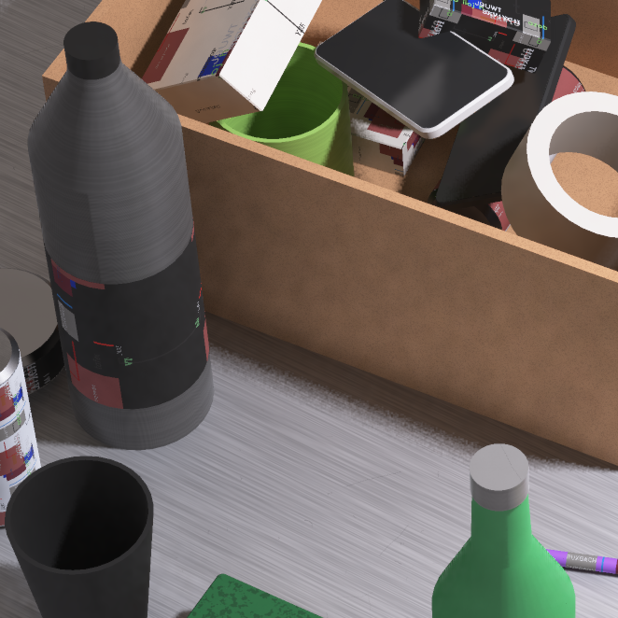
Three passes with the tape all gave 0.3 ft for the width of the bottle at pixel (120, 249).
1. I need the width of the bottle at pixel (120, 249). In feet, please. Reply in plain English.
0.3 ft wide.
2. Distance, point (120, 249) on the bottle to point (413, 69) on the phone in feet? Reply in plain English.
It comes to 0.9 ft.
